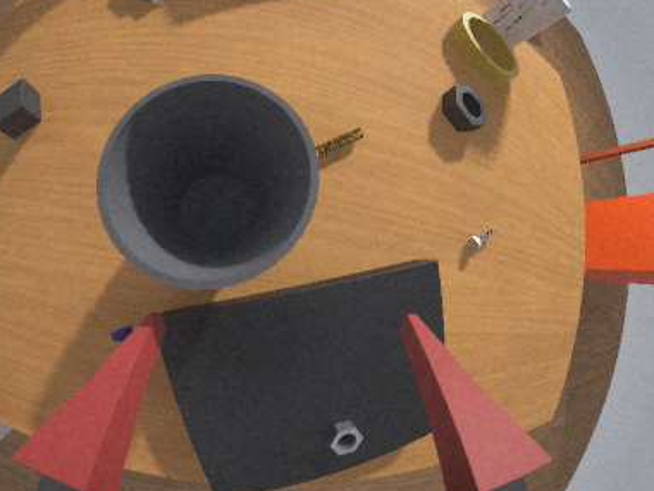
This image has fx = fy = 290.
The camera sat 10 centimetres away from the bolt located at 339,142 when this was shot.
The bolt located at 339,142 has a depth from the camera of 10 centimetres.
